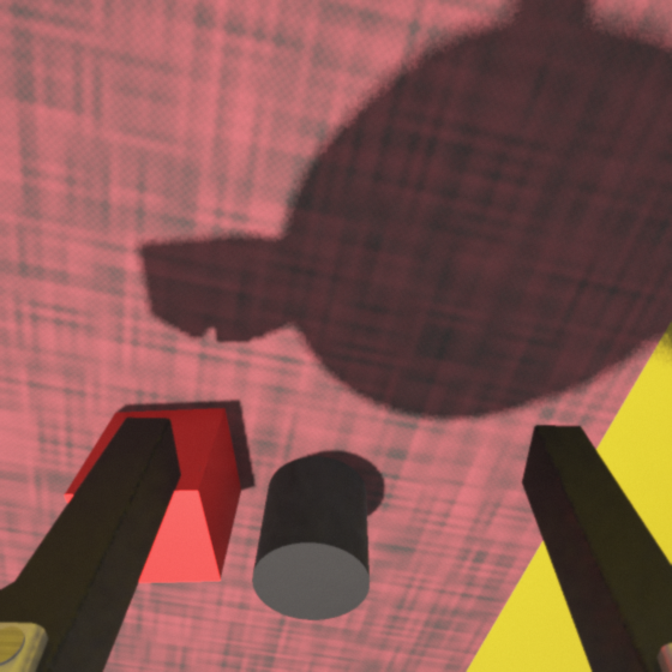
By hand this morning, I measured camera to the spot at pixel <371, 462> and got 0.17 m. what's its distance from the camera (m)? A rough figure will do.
0.17 m
